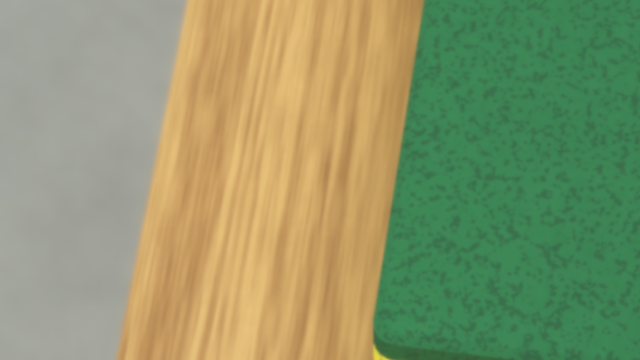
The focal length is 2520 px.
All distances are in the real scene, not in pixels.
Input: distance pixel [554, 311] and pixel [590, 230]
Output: My estimate is 1.2cm.
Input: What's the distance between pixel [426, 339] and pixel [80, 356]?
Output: approx 88.7cm
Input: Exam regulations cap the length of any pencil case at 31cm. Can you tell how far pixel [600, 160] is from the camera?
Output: 30.1cm.
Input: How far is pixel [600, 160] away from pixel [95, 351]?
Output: I'd say 88.1cm.
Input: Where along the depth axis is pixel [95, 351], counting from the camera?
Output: 116.7cm.
